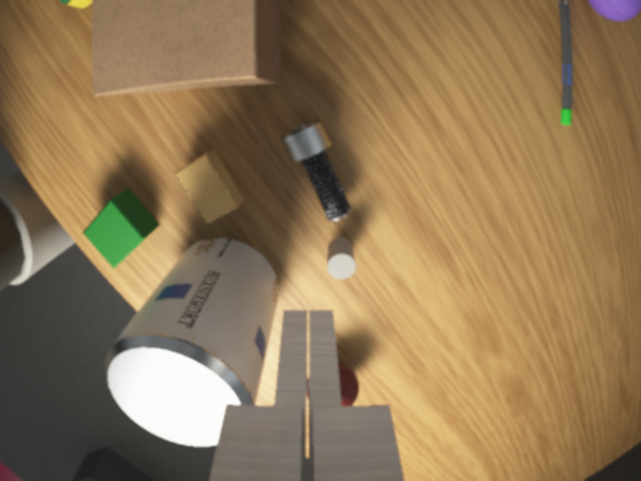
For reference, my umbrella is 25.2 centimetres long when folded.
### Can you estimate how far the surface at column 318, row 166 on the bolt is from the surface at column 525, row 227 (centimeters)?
Approx. 15 centimetres

